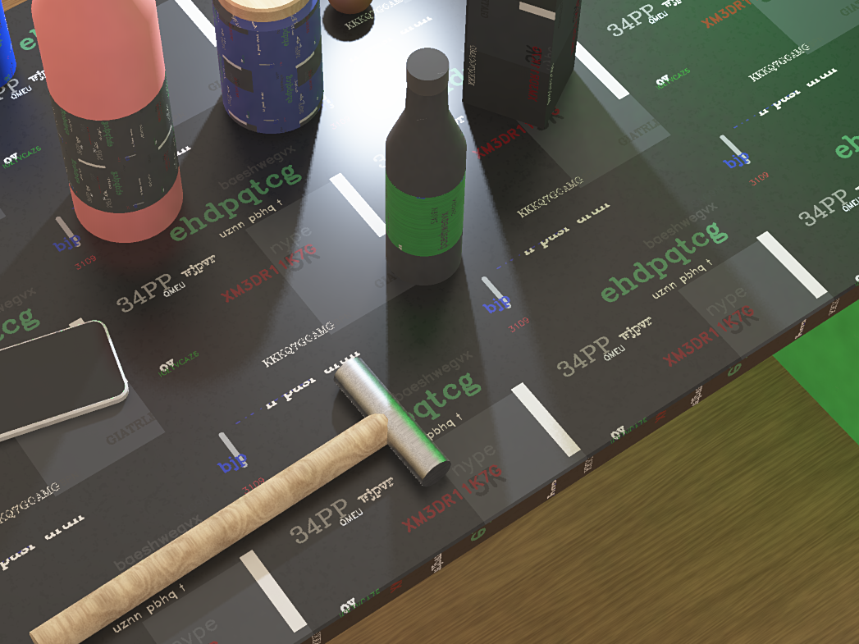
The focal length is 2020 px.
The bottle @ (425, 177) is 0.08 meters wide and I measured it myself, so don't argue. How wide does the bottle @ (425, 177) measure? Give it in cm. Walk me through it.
Actual span: about 8.0 cm (your figure)
No estimate is needed, so the answer is 8.0 cm.
